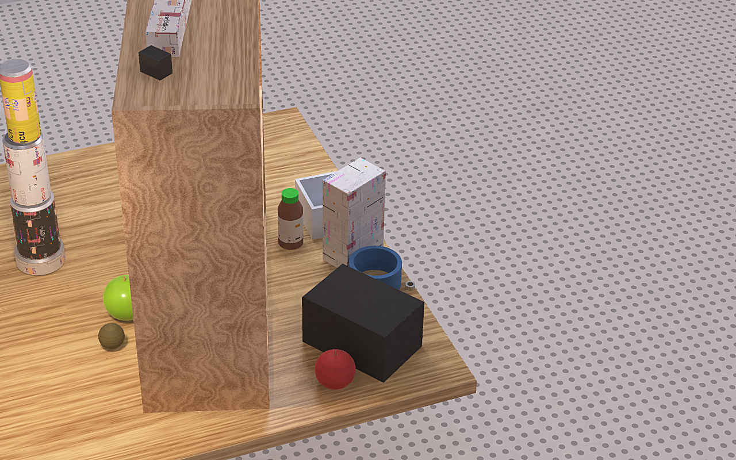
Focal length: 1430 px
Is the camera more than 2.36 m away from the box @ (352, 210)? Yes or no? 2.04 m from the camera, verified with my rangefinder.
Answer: No.
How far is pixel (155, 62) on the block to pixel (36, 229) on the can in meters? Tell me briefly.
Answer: 0.5 m
